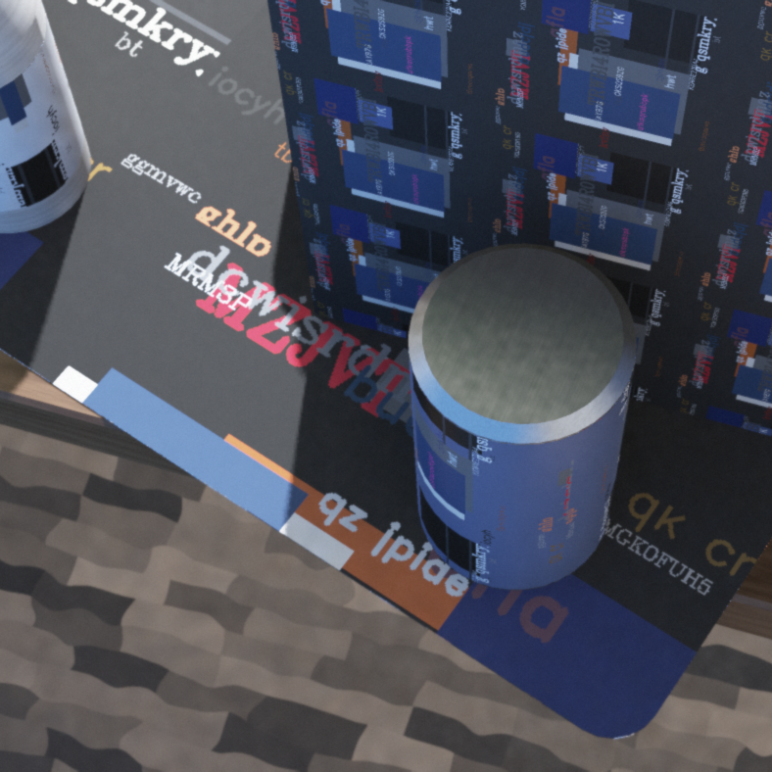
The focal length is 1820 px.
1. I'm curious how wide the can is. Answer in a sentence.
The width across the can works out to 6.2 cm.
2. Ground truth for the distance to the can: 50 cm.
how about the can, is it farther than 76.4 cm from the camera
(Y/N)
N
